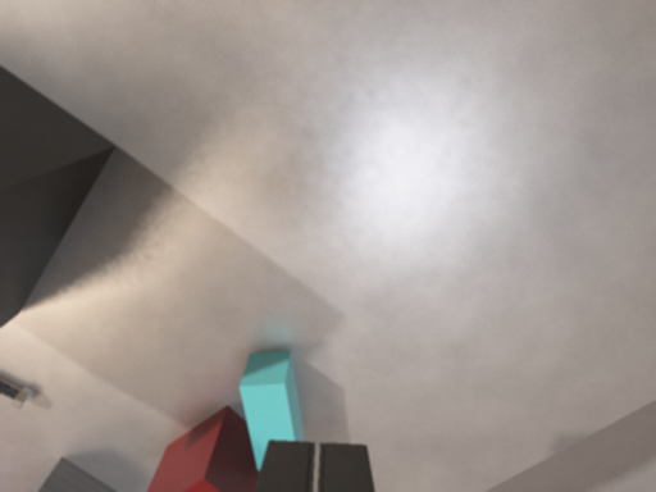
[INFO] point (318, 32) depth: 17.6 centimetres.
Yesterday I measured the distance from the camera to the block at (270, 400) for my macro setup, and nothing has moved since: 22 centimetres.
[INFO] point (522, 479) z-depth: 115.7 centimetres.
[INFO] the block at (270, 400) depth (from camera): 22 centimetres.
